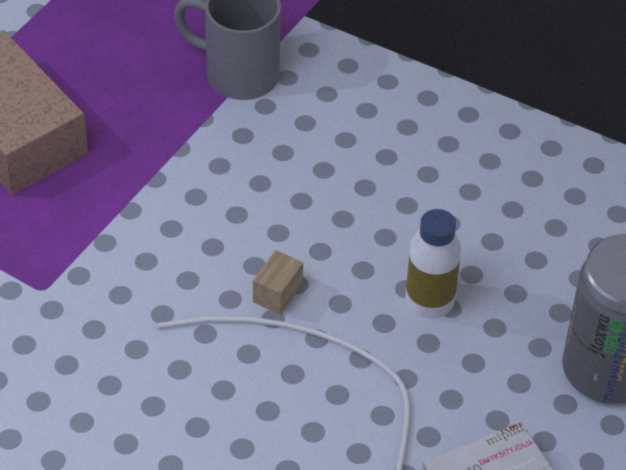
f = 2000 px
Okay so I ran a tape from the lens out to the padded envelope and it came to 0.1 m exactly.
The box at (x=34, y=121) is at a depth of 1.8 m.
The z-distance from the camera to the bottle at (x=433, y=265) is 1.69 m.
